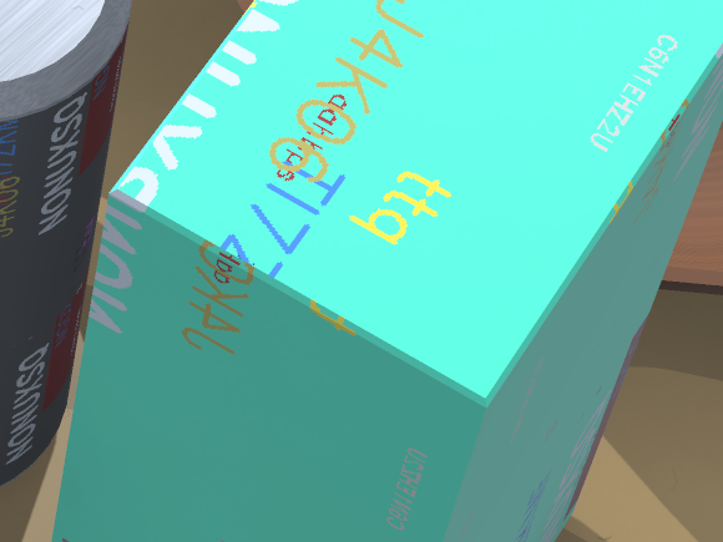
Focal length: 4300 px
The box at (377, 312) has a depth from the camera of 601 millimetres.
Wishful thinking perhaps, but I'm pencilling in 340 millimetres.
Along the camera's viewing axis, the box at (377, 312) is 601 millimetres out.
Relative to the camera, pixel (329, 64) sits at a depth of 622 millimetres.
